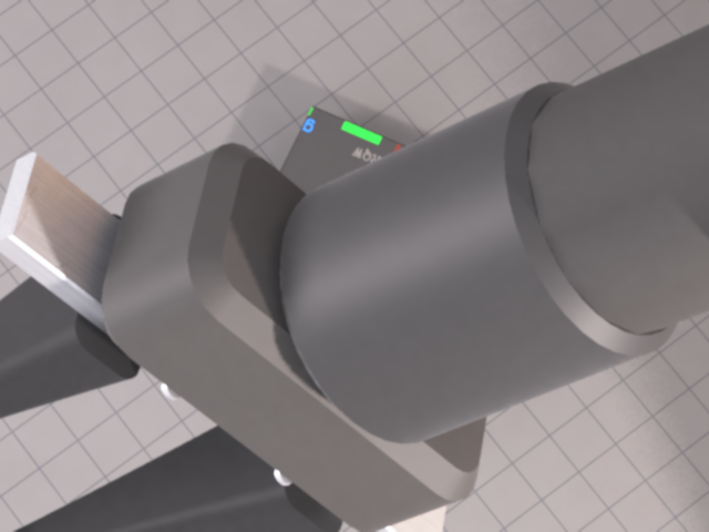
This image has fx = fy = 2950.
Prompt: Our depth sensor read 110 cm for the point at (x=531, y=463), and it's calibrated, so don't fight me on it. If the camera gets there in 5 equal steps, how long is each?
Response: It works out to 22 cm.

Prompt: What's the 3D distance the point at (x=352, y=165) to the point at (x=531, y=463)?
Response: A straight line from the point at (x=352, y=165) to the point at (x=531, y=463) would be 13 cm long.

